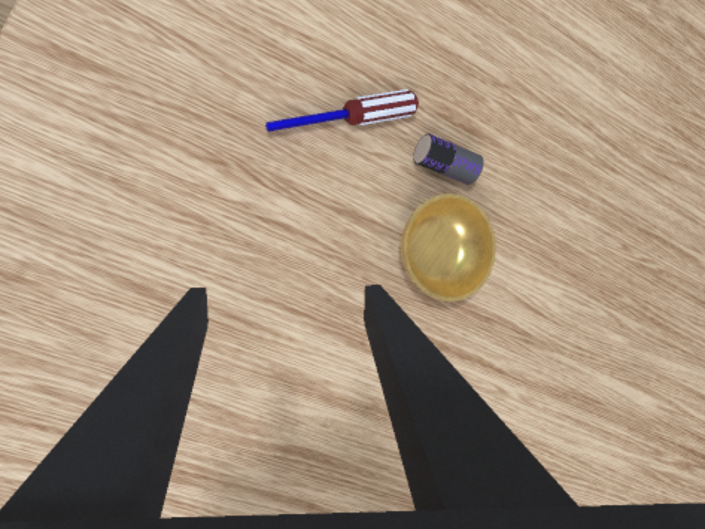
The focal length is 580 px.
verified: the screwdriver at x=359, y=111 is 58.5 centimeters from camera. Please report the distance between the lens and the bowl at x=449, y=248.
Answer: 65.7 centimeters
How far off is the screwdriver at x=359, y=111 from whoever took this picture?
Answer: 58.5 centimeters
